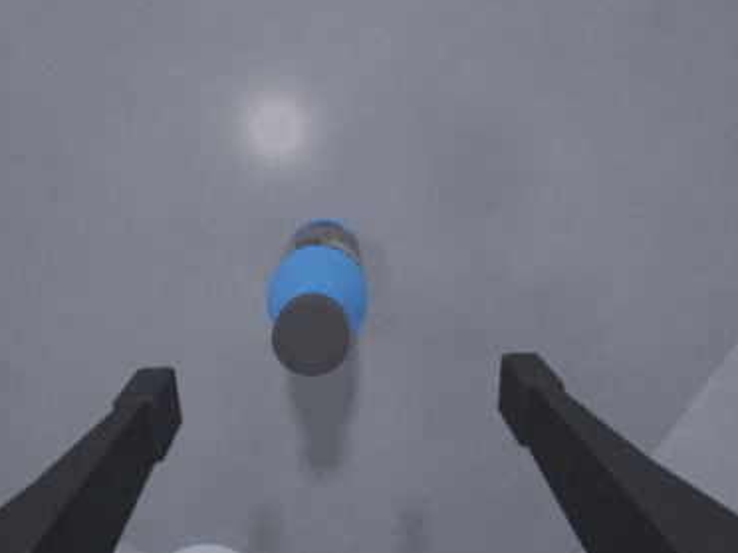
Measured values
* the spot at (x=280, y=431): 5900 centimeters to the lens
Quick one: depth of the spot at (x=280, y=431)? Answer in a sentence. About 36.8 centimeters, going by the photo. Is 5900 centimeters a typo?
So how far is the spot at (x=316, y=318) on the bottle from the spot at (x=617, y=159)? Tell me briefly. Around 25.2 centimeters.
